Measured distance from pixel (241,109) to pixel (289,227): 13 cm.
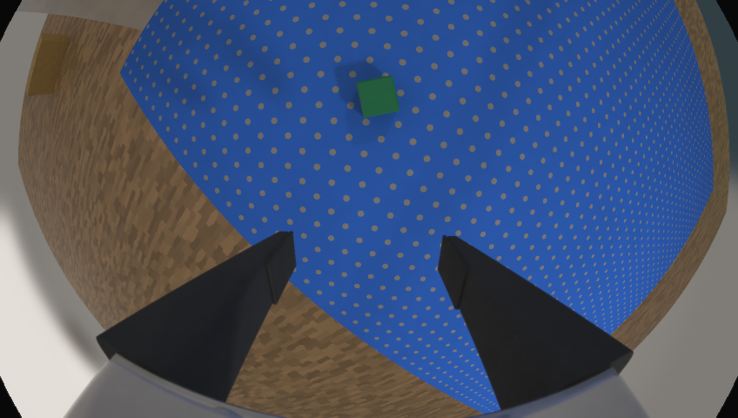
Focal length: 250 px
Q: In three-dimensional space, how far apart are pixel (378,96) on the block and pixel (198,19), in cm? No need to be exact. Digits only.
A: 23
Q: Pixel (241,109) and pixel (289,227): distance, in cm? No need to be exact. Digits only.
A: 13
